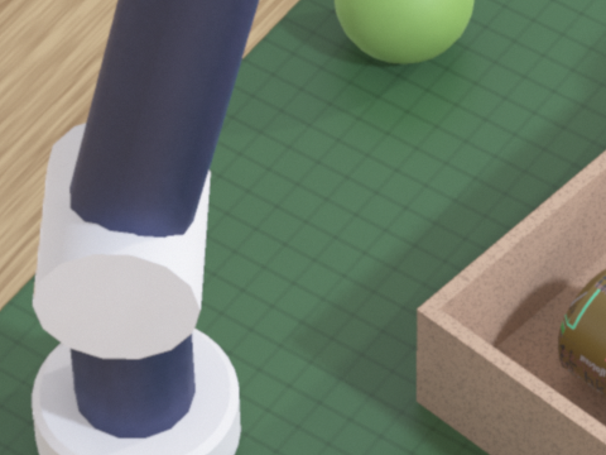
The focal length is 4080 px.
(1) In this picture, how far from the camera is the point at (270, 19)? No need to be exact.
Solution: The camera is 323 cm from the point at (270, 19).
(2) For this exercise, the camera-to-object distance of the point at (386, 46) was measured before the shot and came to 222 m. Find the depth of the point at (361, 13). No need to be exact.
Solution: Roughly 222 cm from the viewpoint.
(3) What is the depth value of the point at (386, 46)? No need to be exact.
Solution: Roughly 222 cm. The 222 m figure must have the wrong number or unit.
